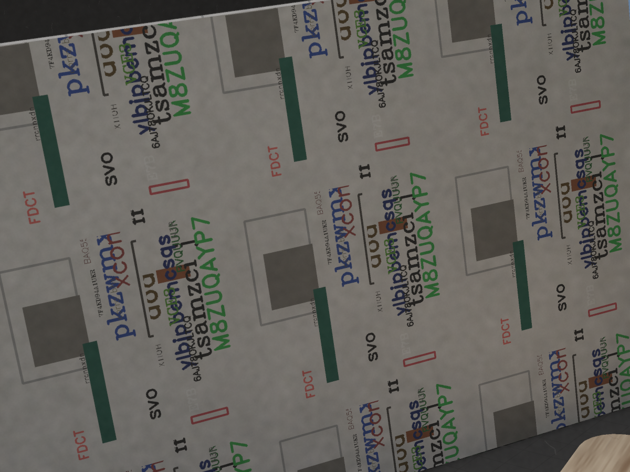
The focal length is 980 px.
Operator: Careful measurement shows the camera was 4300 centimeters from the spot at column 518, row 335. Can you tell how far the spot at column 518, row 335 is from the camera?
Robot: It looks closer to 39.3 centimeters, so I'd double-check that 4300 centimeters.
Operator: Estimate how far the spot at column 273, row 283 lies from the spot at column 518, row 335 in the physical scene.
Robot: 10.7 centimeters
